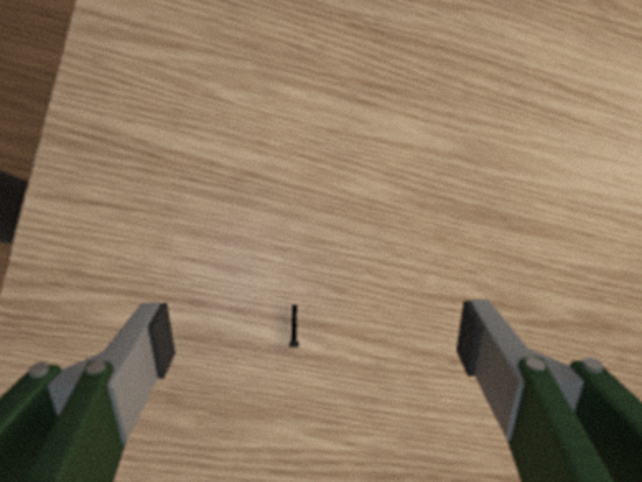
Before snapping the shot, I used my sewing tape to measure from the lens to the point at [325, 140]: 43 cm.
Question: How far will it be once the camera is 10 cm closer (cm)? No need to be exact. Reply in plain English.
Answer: Going by the figure you gave, it's 33 cm.

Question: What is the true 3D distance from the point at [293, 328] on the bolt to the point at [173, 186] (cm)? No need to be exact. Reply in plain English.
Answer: I get 17 cm.

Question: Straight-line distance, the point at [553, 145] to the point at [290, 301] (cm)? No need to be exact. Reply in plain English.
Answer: 32 cm

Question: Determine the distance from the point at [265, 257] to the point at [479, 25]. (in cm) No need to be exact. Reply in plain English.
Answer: 33 cm

